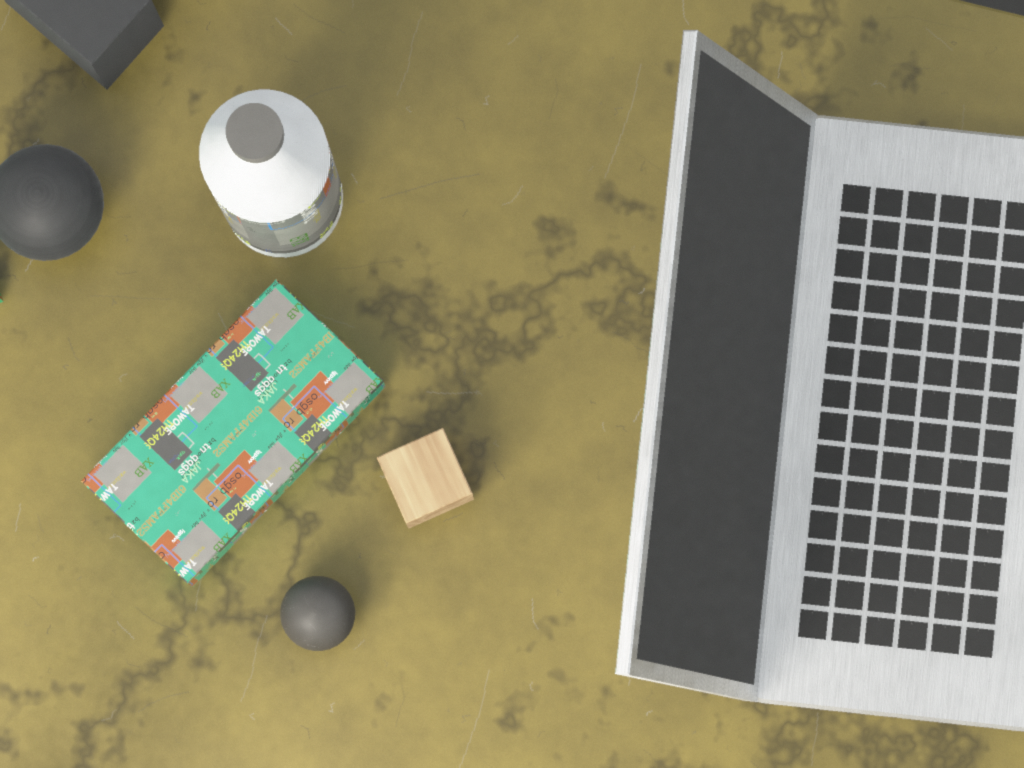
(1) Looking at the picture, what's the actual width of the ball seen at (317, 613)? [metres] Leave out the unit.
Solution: 0.04
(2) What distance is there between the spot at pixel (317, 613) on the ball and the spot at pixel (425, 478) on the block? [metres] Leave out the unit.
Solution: 0.1
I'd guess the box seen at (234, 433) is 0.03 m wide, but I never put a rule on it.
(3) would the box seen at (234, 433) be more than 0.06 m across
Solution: yes
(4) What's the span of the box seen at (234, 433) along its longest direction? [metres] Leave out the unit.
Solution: 0.16
